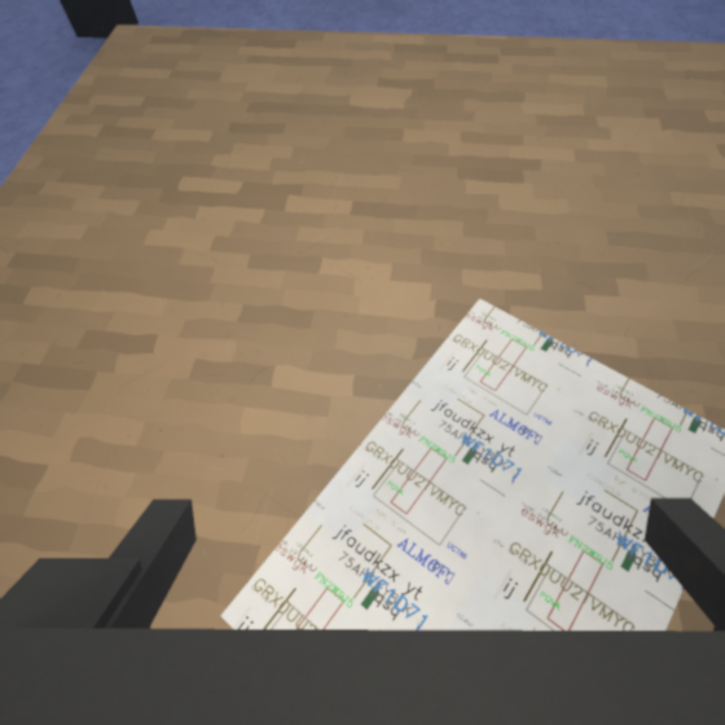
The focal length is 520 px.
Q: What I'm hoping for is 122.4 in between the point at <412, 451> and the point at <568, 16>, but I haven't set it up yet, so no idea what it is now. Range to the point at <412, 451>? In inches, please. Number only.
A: 14.1
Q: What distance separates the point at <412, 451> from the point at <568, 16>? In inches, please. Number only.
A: 106.7
